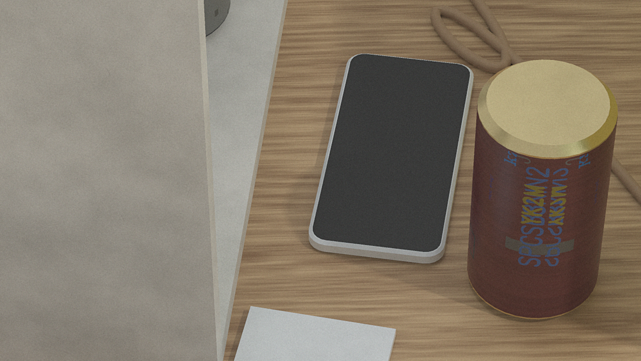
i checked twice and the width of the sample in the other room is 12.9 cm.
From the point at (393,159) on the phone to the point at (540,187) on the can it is 15.4 cm.
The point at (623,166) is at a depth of 120.9 cm.
